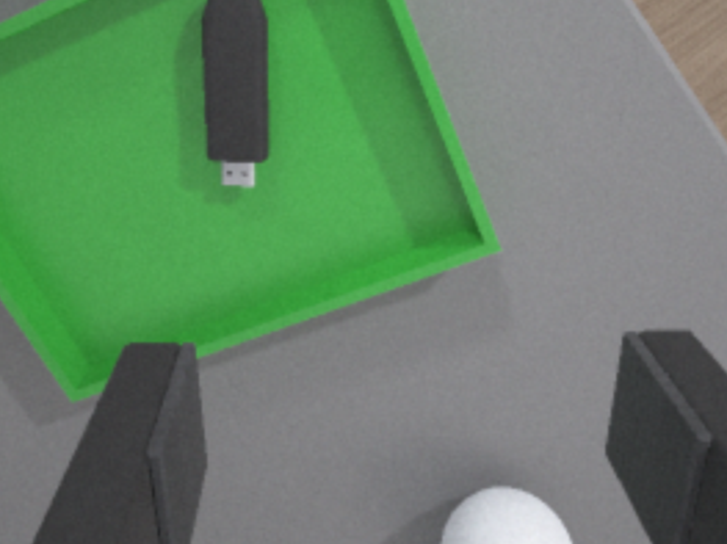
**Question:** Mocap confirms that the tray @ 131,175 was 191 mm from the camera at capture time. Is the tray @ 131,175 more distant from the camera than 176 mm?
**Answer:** Yes

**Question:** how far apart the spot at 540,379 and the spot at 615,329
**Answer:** Approximately 28 mm

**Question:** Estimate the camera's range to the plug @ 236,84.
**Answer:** Approximately 170 mm

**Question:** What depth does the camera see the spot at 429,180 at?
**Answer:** Approximately 191 mm

